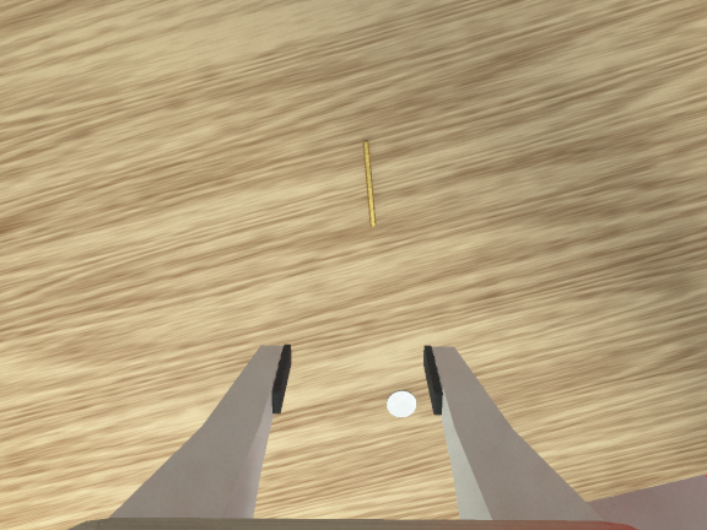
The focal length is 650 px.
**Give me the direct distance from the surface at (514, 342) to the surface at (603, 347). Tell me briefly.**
Looks like 65 mm.

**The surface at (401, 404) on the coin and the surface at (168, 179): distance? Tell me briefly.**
Just about 232 mm.

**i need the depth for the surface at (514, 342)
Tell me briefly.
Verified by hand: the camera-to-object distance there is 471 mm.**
Depth: 471 mm.

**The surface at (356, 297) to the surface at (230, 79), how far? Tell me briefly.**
It comes to 169 mm.

